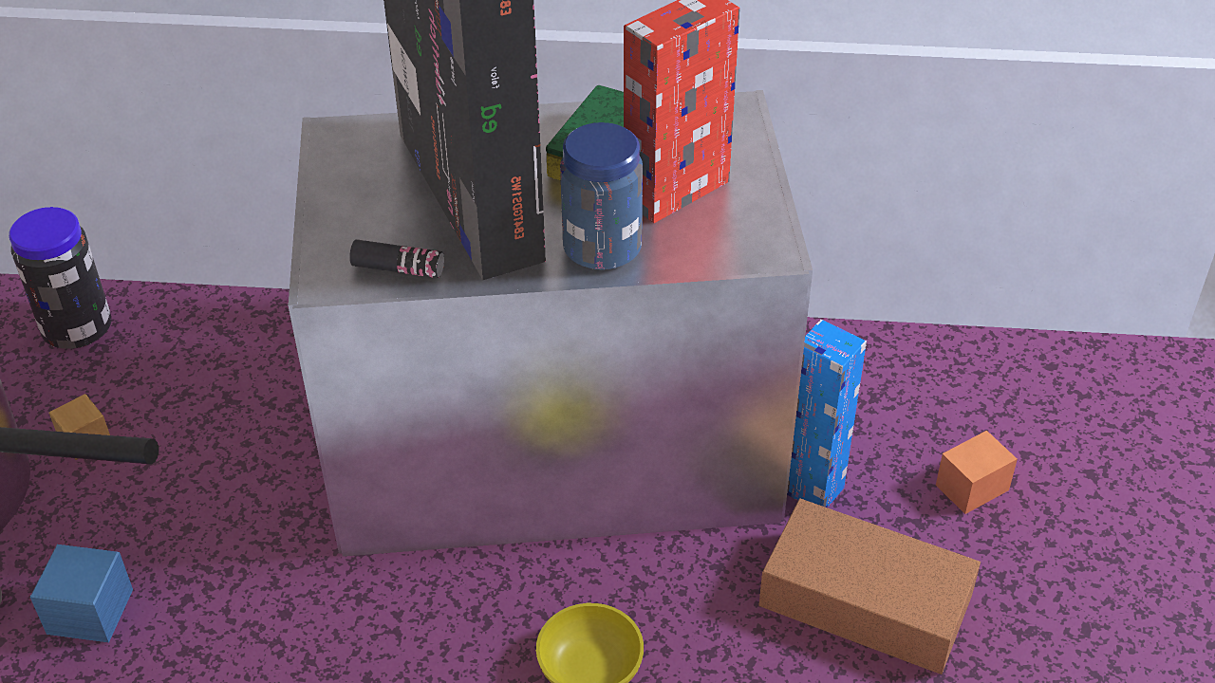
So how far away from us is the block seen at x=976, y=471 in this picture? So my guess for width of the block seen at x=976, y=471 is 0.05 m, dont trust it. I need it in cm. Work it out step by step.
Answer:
Physical size ≈ 7.0 cm
Edges: (942, 490), (1010, 453)
Apparent size = sqrt((1010 - 942)^2 + (490 - 453)^2) = 77 px
Focal length ≈ 1570 px
Distance = focal length * physical size / apparent size = 1570 * 7.0 / 77 = 142.7 cm
